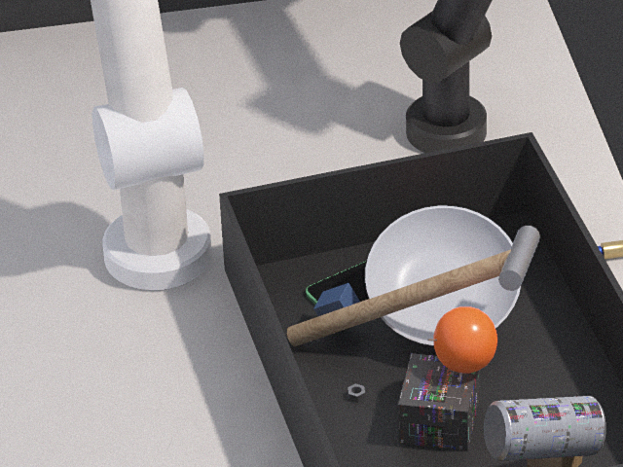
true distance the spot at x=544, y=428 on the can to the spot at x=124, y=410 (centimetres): 52
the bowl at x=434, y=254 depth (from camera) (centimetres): 338
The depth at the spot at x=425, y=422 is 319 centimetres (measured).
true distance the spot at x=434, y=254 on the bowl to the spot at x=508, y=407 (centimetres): 36
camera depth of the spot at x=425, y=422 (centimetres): 319
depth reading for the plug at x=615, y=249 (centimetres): 346
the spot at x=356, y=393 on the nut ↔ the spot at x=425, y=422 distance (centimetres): 12
